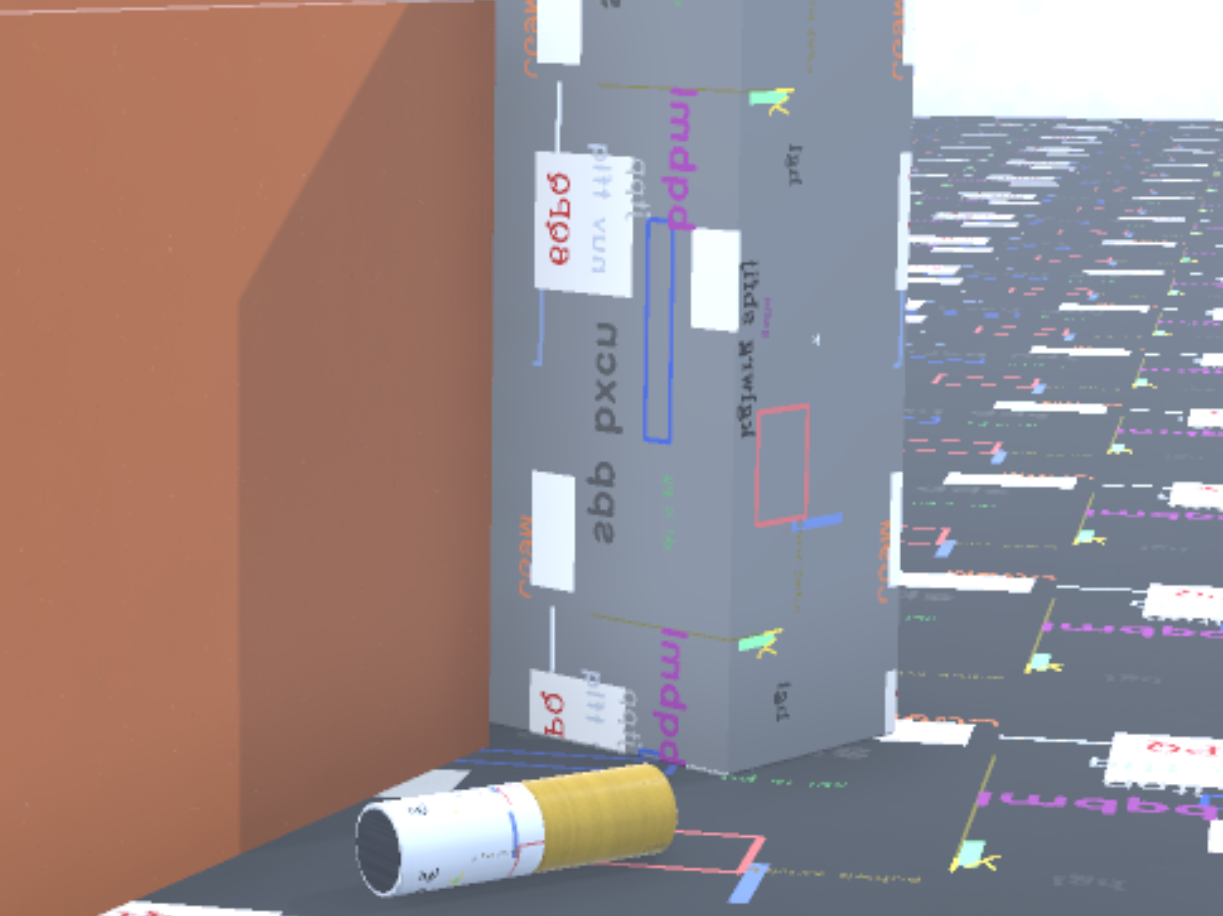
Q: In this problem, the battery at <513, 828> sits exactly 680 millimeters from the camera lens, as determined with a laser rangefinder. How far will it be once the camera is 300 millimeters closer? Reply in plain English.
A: It works out to 380 millimeters.
